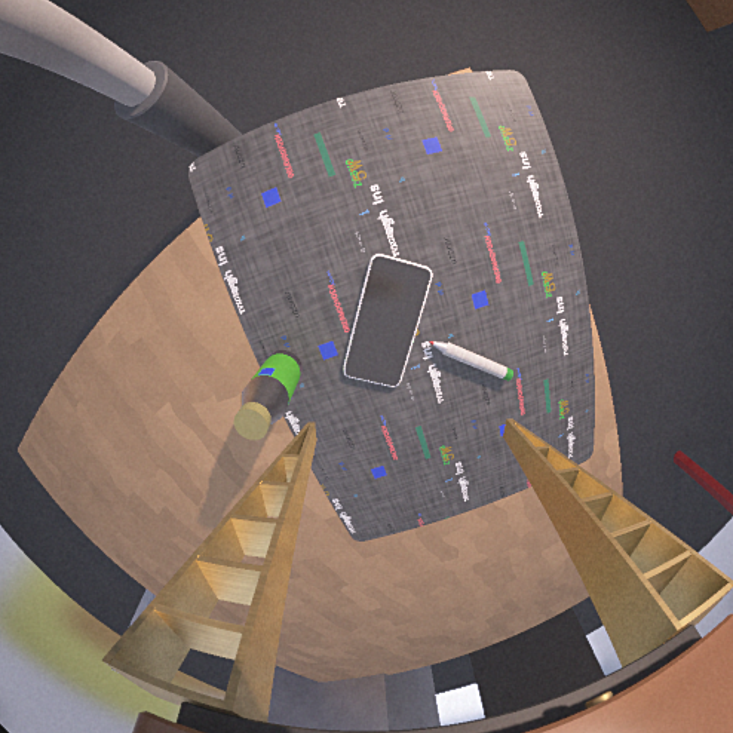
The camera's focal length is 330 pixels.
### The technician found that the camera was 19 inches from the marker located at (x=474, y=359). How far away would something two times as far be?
That comes to 38 inches.

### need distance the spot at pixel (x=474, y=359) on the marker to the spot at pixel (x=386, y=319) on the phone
Straight line: 5.9 inches.

